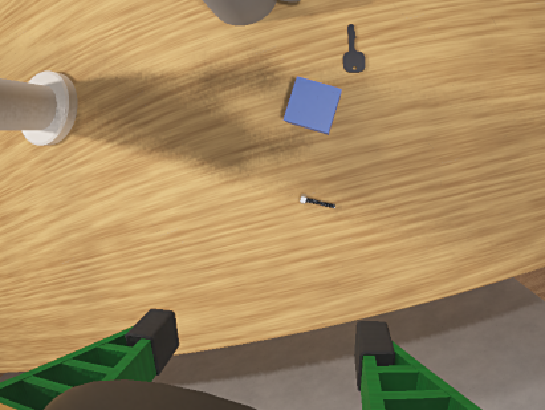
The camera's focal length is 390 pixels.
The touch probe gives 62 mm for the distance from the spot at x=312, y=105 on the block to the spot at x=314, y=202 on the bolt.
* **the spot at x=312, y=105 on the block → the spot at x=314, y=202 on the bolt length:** 62 mm.
